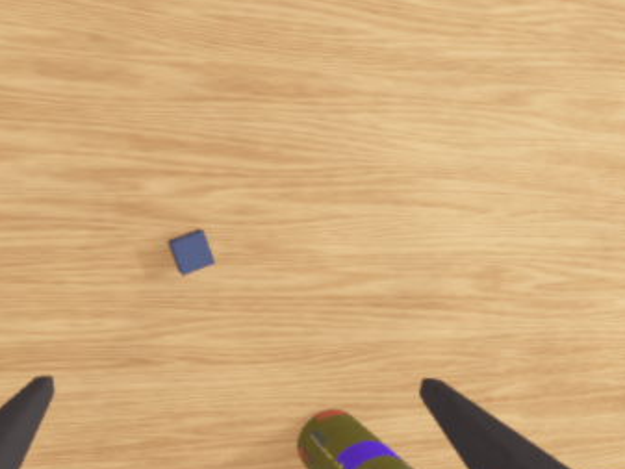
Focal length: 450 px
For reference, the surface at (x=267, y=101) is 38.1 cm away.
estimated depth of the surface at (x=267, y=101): 38.1 cm
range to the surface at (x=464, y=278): 47.4 cm
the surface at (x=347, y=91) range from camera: 41 cm
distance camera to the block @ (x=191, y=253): 33.4 cm
